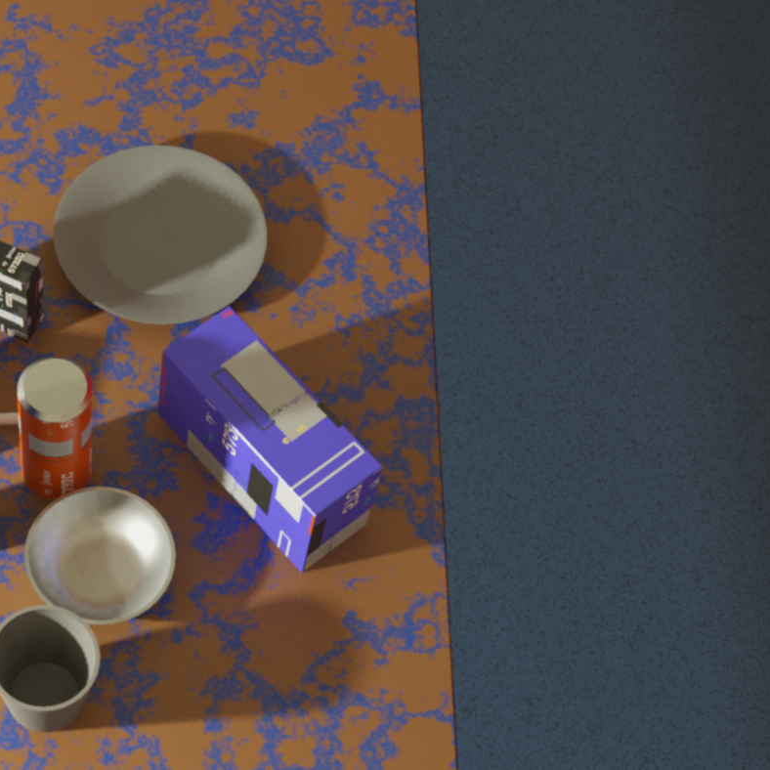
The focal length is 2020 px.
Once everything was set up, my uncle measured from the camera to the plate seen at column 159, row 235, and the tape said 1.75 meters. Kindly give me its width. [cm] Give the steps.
Distance ~ 175.0 cm (your figure)
Edges: (54, 235), (266, 235)
Apparent size = 266 - 54 = 212 px
Real size = distance * apparent size / focal length = 175.0 * 212 / 2020 = 18.4 cm
